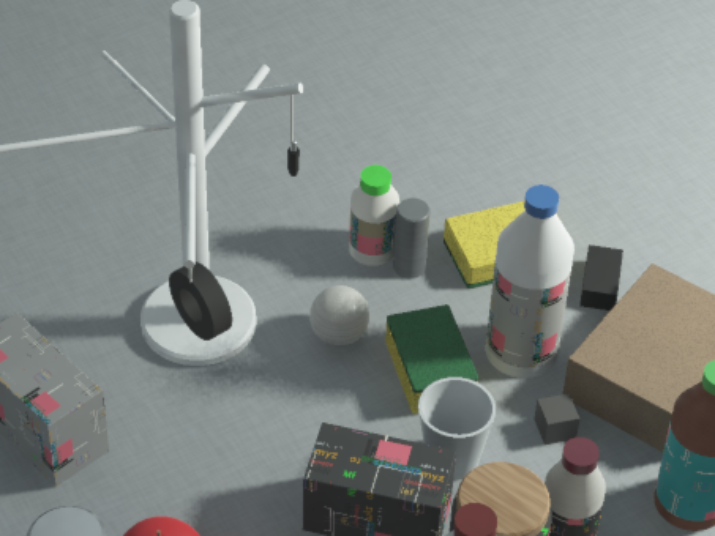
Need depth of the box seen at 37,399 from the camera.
1.75 metres
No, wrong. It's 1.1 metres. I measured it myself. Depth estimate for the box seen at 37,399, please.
1.1 metres
